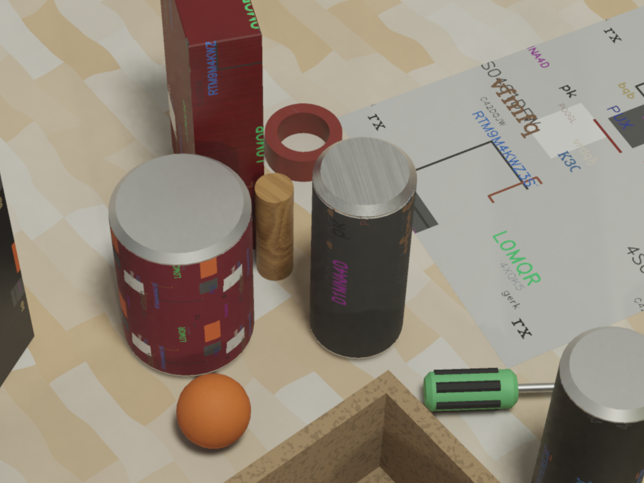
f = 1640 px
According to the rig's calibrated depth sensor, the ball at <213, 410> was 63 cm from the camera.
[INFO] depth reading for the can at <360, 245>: 61.5 cm.
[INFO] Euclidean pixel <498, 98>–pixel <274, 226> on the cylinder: 15.4 cm.
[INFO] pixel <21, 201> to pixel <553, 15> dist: 27.6 cm.
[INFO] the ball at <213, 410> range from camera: 63 cm.
